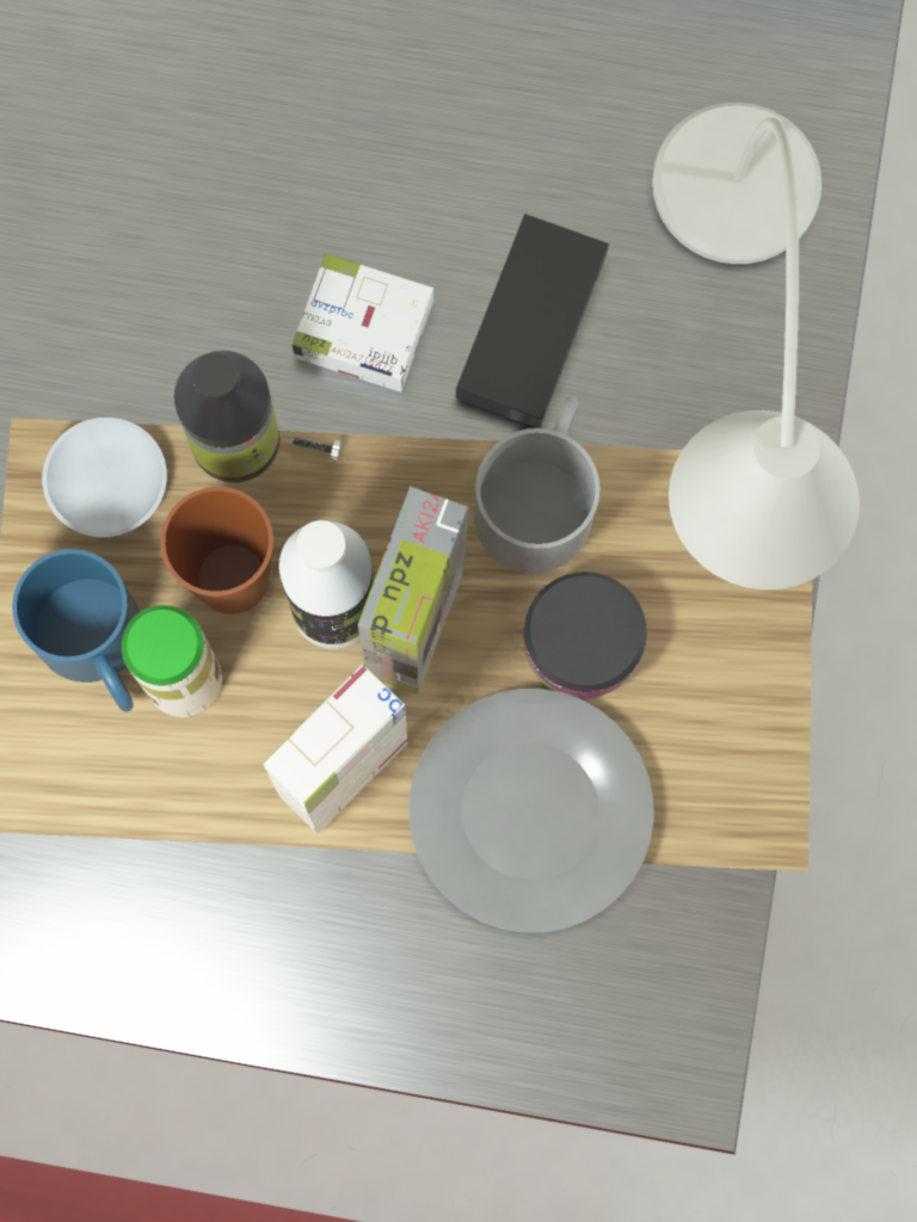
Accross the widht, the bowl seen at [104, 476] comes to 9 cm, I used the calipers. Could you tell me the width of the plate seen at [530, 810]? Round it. 18 cm
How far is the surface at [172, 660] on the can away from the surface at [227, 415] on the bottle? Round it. 18 cm
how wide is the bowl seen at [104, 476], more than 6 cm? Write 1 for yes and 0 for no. 1
